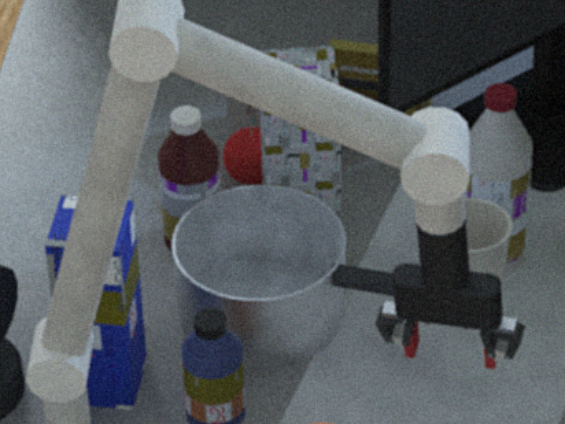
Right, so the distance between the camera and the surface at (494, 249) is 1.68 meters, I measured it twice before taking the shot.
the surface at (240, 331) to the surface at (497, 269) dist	0.19 meters
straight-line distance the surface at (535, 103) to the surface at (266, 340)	0.35 meters
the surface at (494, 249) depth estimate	1.68 meters
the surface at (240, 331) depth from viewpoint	1.68 meters
